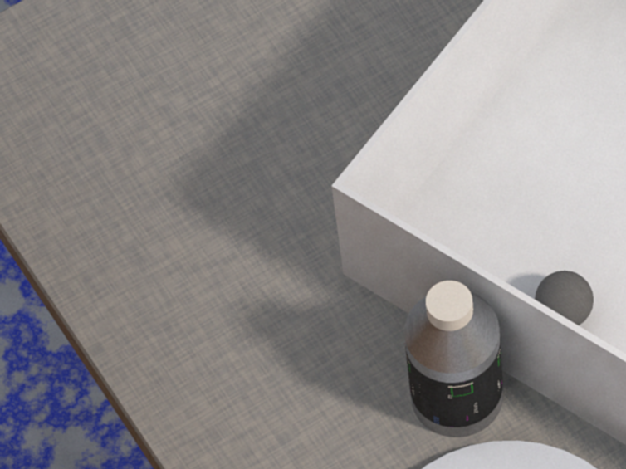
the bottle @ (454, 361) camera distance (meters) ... 2.46
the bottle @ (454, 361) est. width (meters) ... 0.06
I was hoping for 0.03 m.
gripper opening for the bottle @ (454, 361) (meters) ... 0.06
